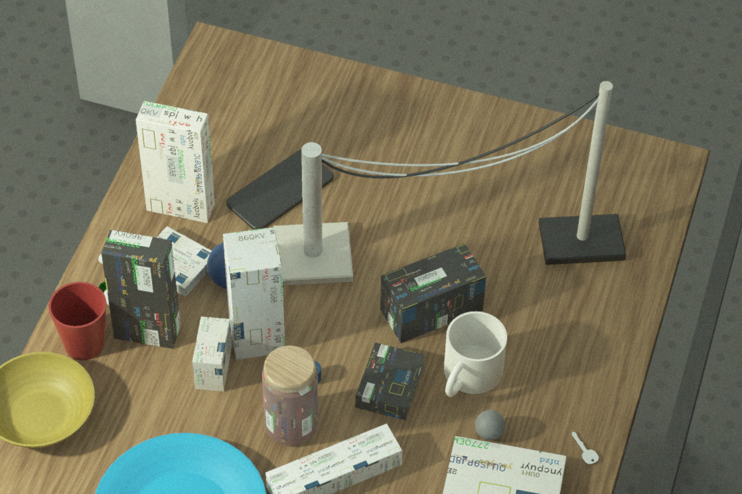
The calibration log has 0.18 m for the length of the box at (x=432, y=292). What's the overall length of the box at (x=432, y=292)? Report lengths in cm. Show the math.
Real size ≈ 18.0 cm (your figure)
Answer: 18.0 cm
